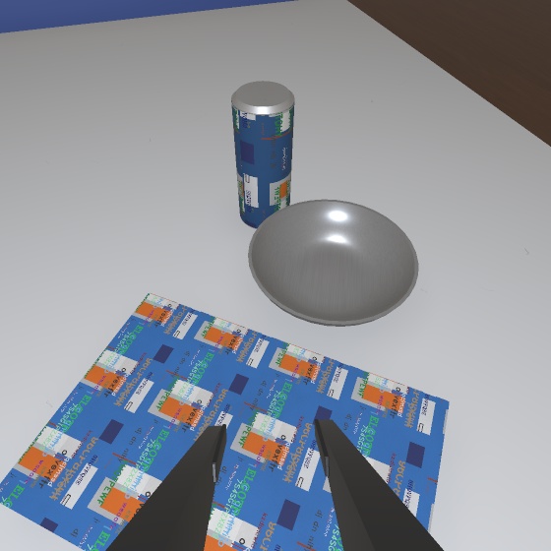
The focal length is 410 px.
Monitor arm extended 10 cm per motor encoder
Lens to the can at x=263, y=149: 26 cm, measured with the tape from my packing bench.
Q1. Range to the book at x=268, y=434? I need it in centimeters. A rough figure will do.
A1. about 20 cm

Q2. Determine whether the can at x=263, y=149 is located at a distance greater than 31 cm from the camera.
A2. no

